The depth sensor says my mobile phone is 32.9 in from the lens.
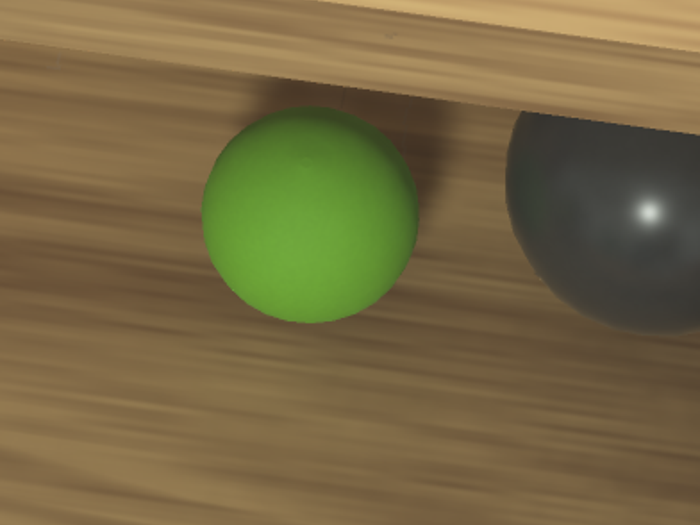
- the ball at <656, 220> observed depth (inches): 18.4
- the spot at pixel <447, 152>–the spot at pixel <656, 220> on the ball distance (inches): 2
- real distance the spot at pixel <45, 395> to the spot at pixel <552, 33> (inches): 7.1
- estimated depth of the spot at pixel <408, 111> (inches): 20.2
